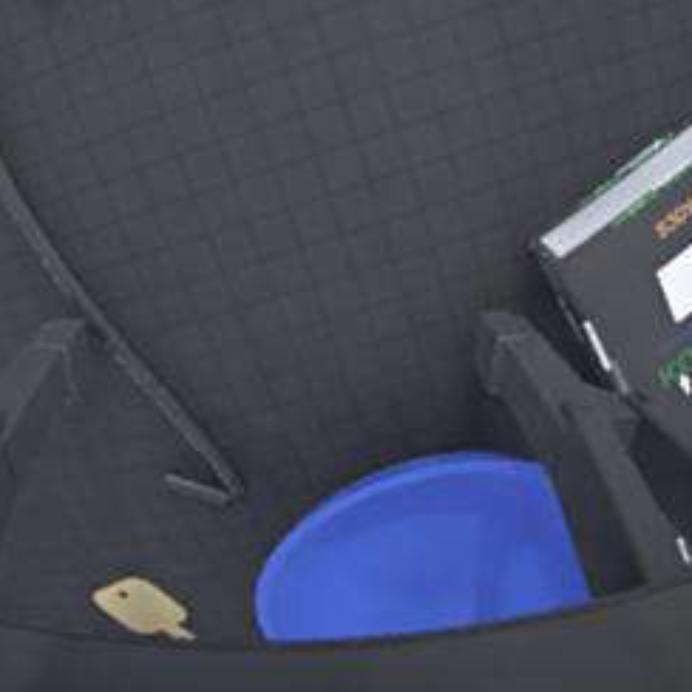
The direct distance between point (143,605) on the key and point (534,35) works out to 8.2 inches.
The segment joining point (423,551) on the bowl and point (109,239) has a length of 5.1 inches.
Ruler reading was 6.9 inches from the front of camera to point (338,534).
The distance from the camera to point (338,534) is 6.9 inches.
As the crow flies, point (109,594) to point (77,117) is 6.2 inches.
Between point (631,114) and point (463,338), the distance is 2.8 inches.
